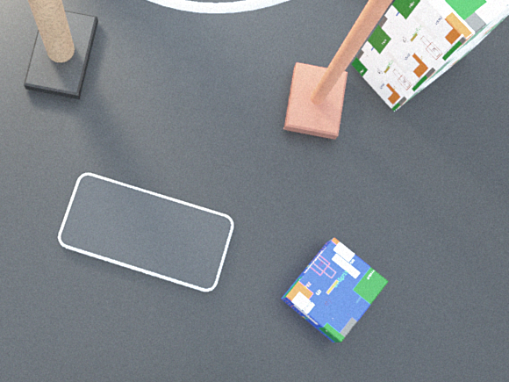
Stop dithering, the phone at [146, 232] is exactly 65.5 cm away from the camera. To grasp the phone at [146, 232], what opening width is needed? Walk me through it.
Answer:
Distance from the camera ≈ 65.5 cm (from the question)
Opposite edges: (134, 268), (158, 194)
Size in the image = √((158 - 134)² + (268 - 194)²) = 78 px
Focal length ≈ 690 px
Real size = distance from the camera × size in the image / focal length = 65.5 × 78 / 690 = 7.4 cm
